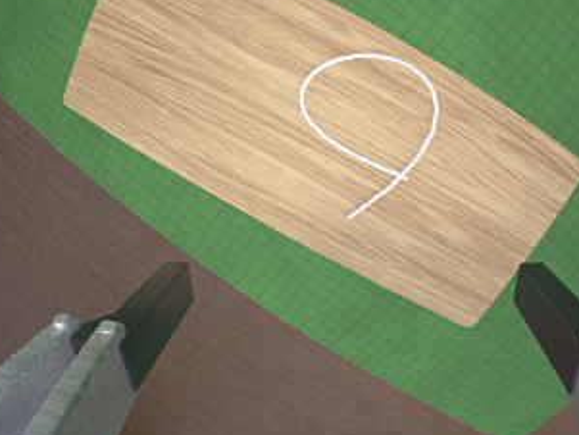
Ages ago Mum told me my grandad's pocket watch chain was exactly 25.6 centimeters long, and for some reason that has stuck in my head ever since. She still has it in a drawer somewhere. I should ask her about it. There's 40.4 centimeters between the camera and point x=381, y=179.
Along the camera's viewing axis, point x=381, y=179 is 40.4 centimeters out.
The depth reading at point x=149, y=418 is 202.9 centimeters.
